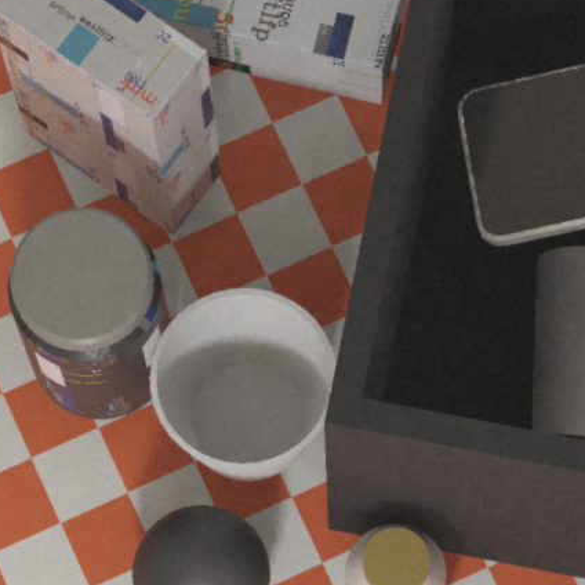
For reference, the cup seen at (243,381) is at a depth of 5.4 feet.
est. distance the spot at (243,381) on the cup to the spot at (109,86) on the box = 0.7 feet
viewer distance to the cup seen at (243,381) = 5.4 feet
